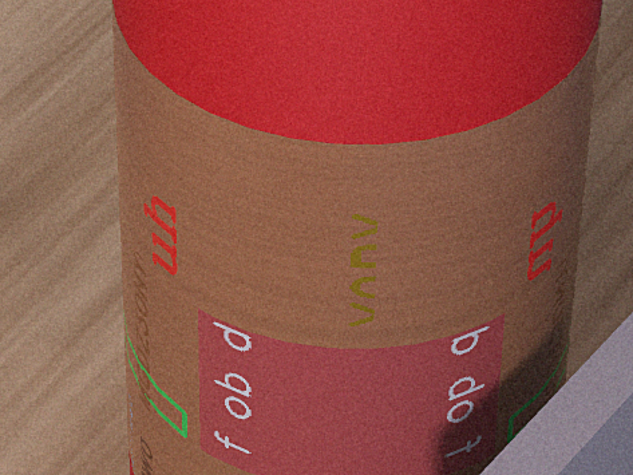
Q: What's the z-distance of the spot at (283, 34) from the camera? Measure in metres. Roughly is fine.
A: ~0.48 meters
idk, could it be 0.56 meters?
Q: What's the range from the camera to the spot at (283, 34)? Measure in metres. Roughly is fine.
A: ~0.48 meters
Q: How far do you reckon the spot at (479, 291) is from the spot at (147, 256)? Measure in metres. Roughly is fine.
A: ~0.06 meters
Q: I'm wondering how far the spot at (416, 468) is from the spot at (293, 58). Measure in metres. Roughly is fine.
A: ~0.1 meters
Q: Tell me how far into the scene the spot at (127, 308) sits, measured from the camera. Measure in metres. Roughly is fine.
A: ~0.57 meters
